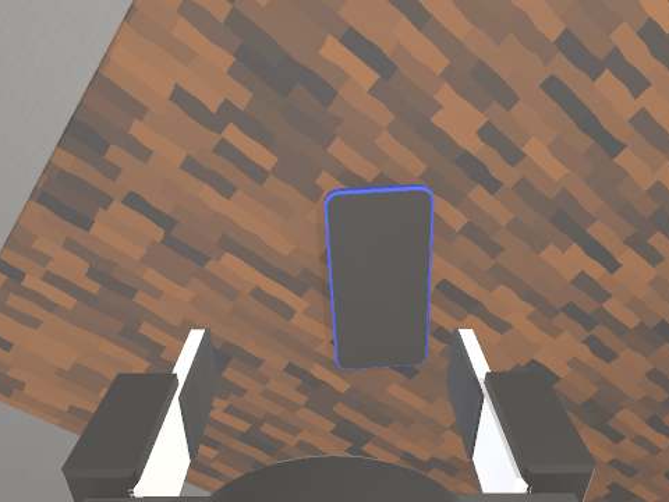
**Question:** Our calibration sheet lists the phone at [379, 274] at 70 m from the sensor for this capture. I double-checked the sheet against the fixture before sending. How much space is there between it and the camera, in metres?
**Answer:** It looks closer to 0.354 m, so I'd double-check that 70 m.

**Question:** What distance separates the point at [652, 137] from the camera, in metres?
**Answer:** About 0.318 m.

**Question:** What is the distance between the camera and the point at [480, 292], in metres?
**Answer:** About 0.373 m.

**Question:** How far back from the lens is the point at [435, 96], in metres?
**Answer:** About 0.304 m.

